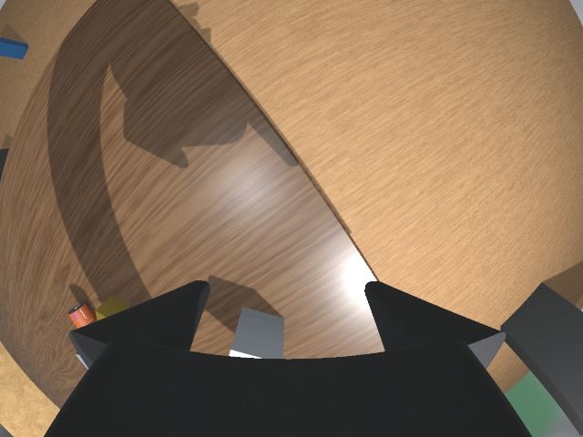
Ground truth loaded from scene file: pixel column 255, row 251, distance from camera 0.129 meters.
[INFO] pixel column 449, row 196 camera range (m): 0.71
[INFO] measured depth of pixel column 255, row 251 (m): 0.129
